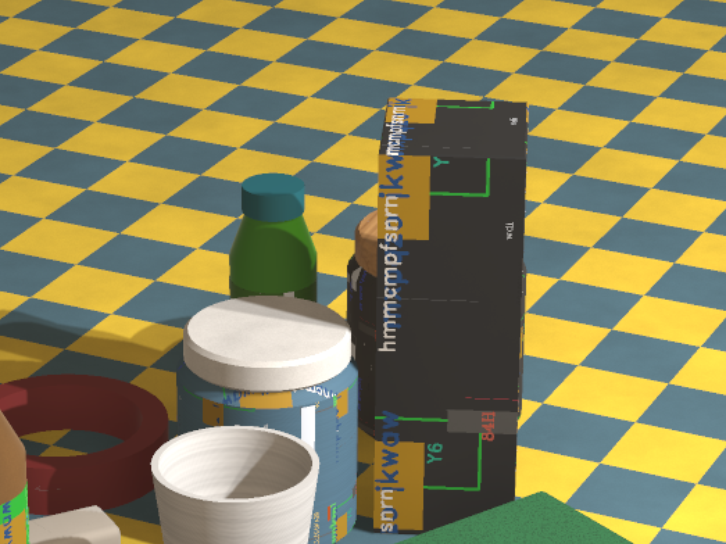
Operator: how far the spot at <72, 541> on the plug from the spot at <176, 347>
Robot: 24 cm
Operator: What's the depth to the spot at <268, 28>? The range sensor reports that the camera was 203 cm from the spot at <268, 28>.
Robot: 203 cm
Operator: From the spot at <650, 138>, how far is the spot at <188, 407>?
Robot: 58 cm
